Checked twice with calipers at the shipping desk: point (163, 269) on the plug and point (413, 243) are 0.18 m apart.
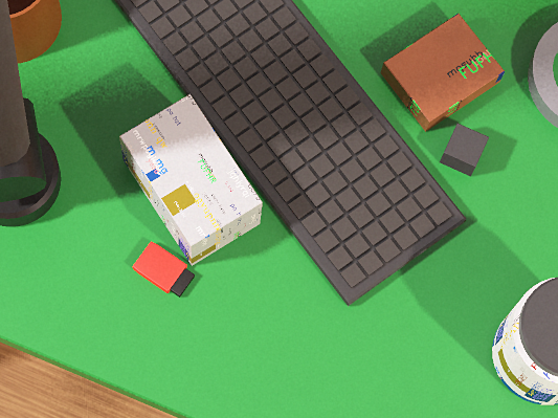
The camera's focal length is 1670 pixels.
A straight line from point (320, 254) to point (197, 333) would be 0.11 m long.
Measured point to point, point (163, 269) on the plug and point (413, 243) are 0.18 m apart.
